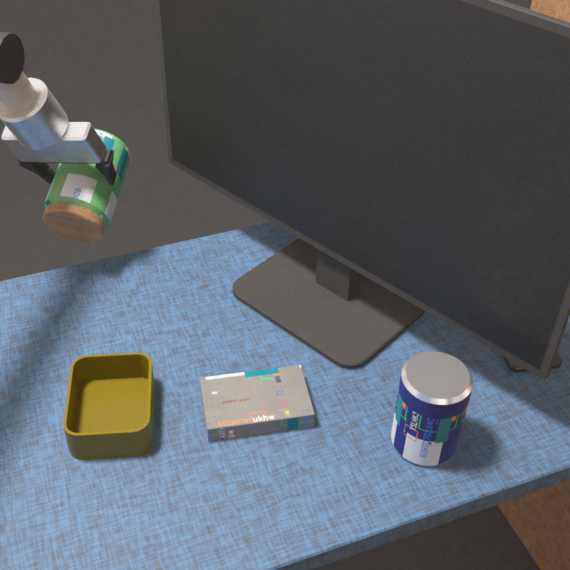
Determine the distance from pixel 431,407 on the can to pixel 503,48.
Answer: 13.8 inches
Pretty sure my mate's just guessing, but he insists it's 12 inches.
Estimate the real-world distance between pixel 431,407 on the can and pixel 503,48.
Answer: 13.8 inches
